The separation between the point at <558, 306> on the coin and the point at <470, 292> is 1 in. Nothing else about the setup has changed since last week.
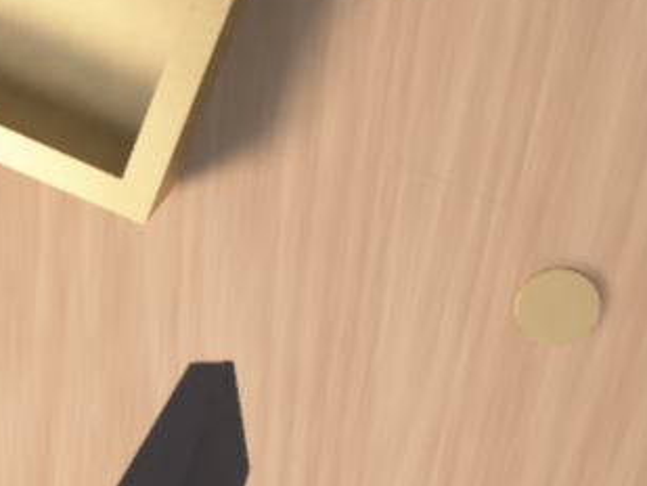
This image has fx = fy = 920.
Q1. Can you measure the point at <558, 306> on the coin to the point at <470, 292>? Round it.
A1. 1 in

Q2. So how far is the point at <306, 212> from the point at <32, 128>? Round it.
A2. 3 in

